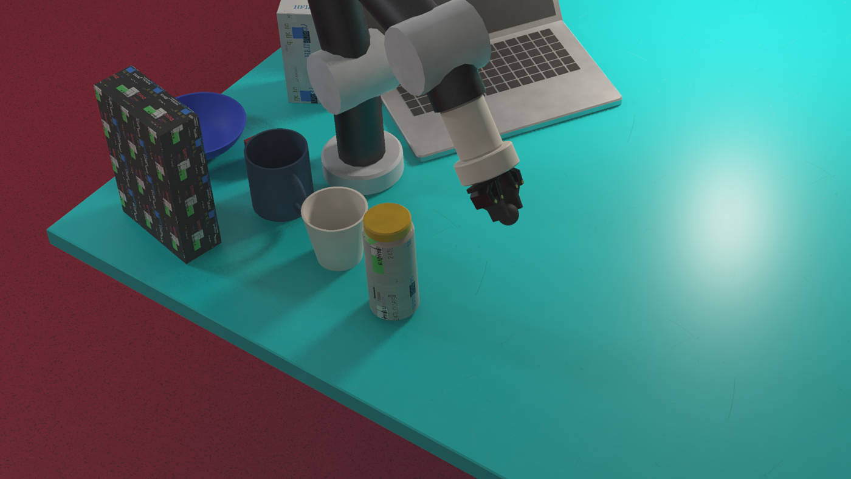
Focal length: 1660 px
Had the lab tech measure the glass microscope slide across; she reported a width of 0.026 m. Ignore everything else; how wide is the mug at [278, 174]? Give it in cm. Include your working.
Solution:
Depth ≈ 222.1 cm
Edge pixels: (248, 180), (311, 170)
Apparent span = √((311 - 248)² + (180 - 170)²) = 64 px
Actual span = depth · apparent span / focal length = 222.1 · 64 / 1660 = 8.6 cm
